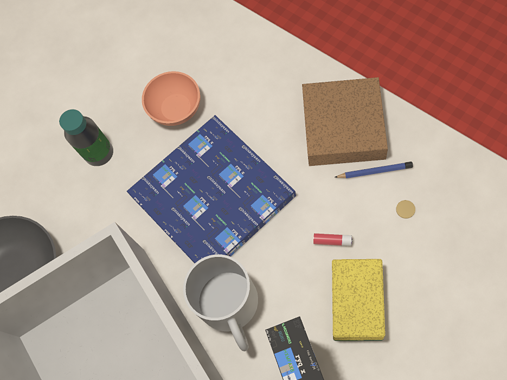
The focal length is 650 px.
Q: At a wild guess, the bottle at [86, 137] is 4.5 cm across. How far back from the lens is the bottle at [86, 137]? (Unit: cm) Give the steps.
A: Real span ≈ 4.1 cm
Endpoints: (73, 147), (97, 126)
Span in pixels = √((97 - 73)² + (147 - 126)²) = 32 px
Distance from the camera = focal length · real span / span in pixels = 650 · 4.1 / 32 = 83.3 cm
